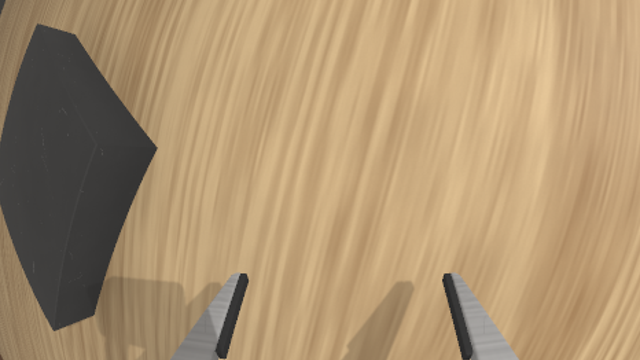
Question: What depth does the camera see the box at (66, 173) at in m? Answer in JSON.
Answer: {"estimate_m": 0.139}

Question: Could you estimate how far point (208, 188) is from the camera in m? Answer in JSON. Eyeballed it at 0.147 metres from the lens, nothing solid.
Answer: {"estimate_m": 0.155}

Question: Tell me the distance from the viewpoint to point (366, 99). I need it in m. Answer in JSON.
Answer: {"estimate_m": 0.128}

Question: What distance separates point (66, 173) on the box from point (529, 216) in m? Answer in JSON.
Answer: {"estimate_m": 0.222}

